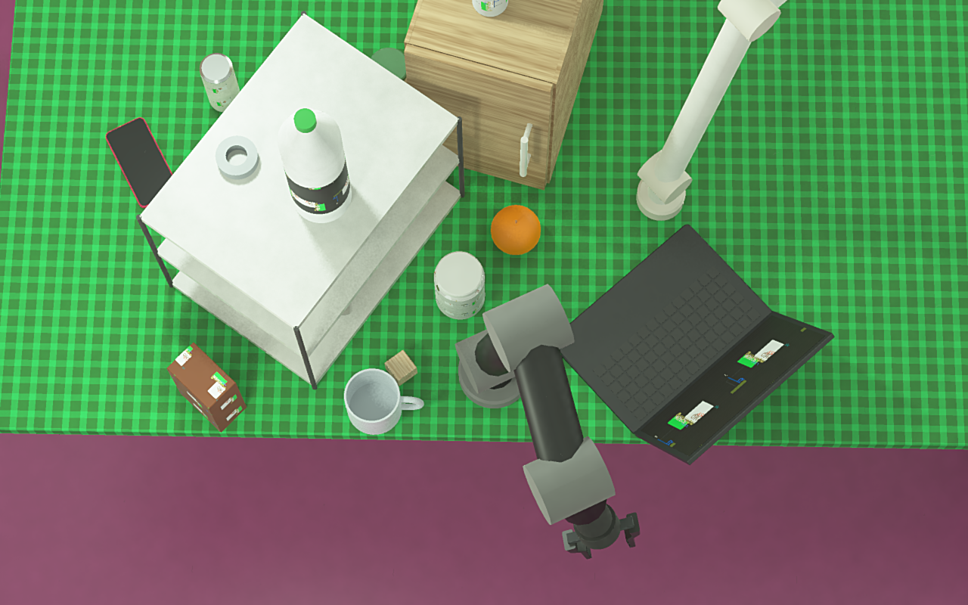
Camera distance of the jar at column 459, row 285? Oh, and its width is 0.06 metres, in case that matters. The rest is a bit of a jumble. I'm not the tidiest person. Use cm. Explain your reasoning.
Actual size = 6.0 cm (given)
Edge pixels: (435, 285), (484, 285)
Size in pixels = 484 - 435 = 49 px
Focal length: about 2230 px
Depth = focal length * actual size / size in pixels = 2230 * 6.0 / 49 = 273.1 cm
